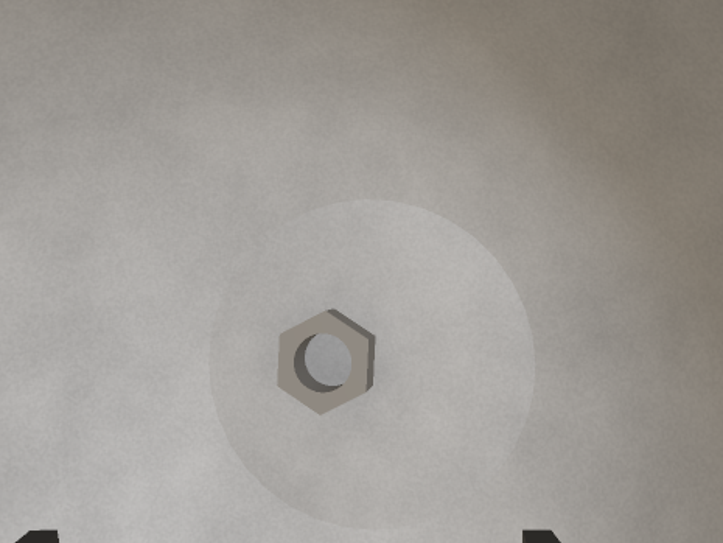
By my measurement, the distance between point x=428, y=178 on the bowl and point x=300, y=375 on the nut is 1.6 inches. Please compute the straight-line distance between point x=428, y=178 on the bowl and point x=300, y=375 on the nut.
1.6 inches.
